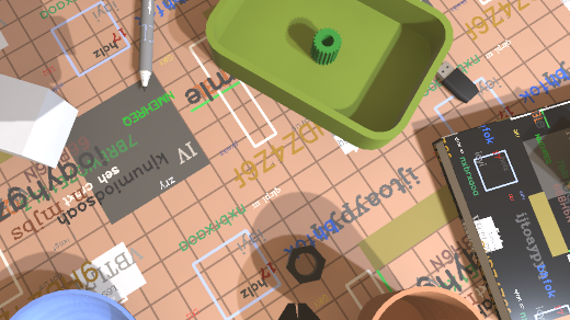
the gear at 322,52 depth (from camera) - 342 mm
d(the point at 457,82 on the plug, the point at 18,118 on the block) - 330 mm
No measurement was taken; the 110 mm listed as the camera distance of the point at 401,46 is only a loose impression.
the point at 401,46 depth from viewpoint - 370 mm
